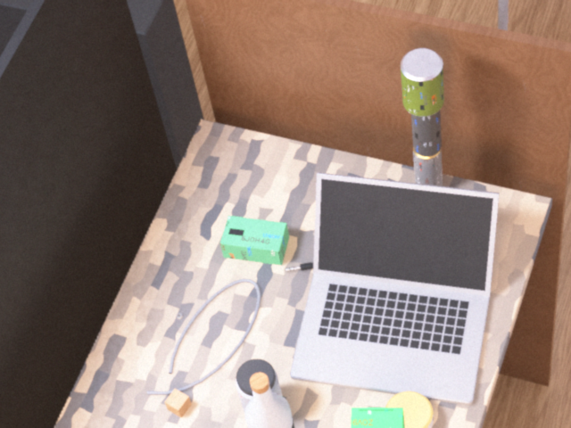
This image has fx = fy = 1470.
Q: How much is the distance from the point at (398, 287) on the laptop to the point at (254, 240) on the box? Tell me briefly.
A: Approximately 0.29 meters.
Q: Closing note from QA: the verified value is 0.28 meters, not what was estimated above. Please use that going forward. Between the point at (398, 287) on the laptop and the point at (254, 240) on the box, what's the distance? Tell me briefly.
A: The stated value is 0.28 meters.
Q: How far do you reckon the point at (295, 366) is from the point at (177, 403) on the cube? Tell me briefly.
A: I get 0.22 meters.
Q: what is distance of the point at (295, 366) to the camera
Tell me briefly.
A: That's 2.61 meters.
